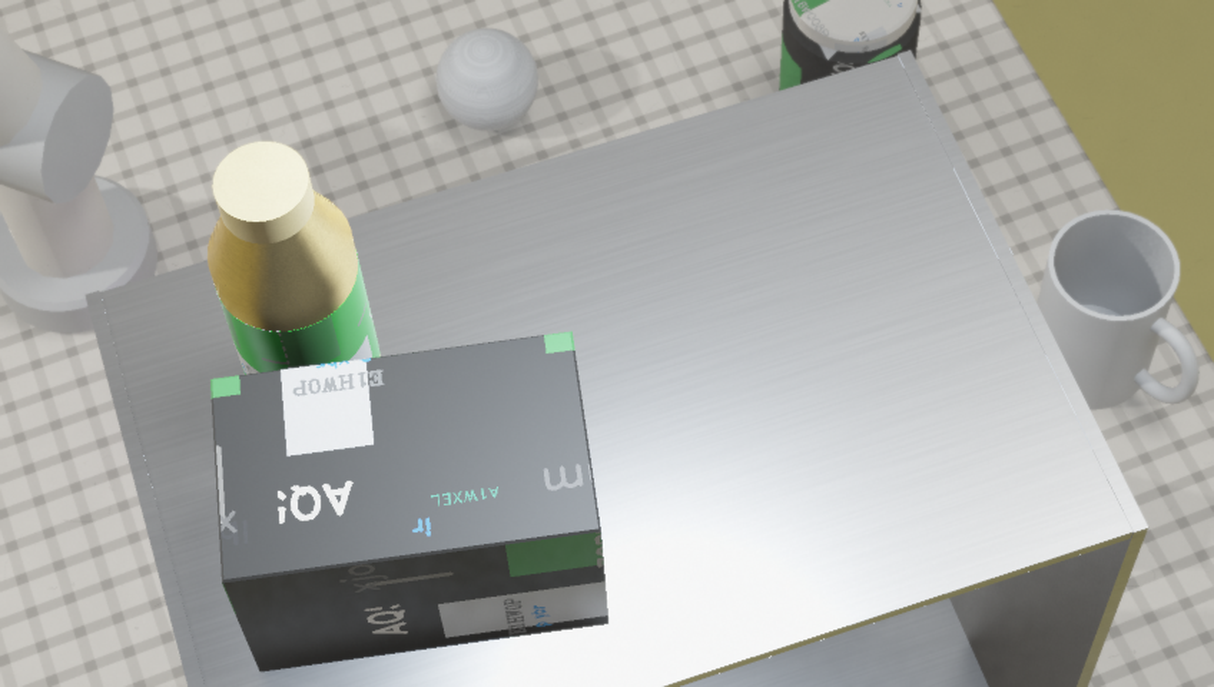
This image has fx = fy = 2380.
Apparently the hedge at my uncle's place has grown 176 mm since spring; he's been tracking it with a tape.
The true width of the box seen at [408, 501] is 118 mm.
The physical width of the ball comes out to 65 mm.
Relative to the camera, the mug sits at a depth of 1461 mm.
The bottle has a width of 47 mm.
